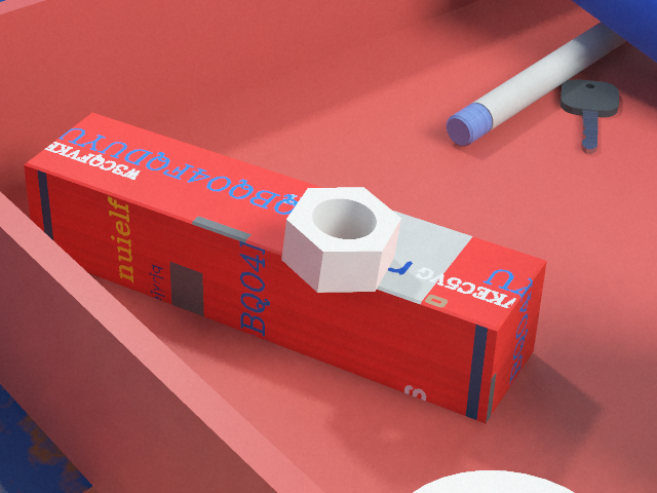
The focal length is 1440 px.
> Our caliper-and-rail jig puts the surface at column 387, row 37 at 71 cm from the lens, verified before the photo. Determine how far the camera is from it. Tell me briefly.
According to the information above, 71 cm.
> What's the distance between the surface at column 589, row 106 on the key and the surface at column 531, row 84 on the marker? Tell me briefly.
3 cm
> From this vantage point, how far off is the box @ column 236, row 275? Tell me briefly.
51.2 cm from the camera.
